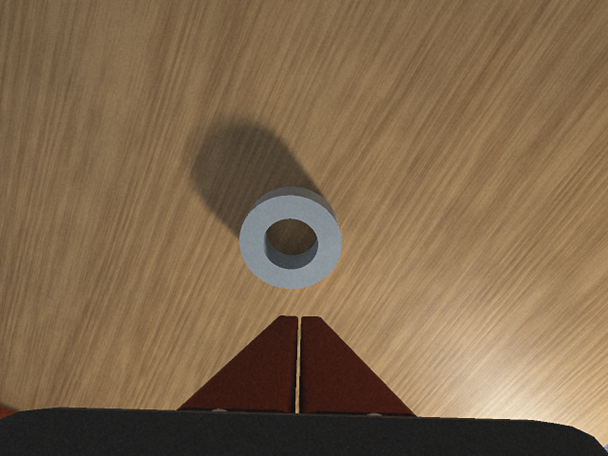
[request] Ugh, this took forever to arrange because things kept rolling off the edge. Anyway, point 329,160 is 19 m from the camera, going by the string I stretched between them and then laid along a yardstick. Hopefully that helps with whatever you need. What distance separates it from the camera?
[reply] Roughly 18.9 cm. The 19 m figure must have the wrong number or unit.
